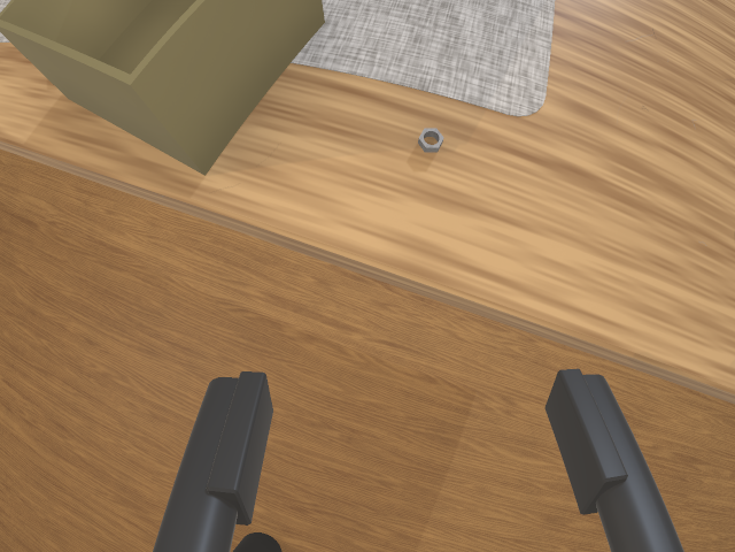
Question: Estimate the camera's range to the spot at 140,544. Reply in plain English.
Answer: 783 millimetres, roughly.

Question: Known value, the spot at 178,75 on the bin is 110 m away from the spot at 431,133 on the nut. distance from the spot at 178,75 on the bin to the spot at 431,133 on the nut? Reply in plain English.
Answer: 110 m can't be right. It looks like about 109 millimetres.

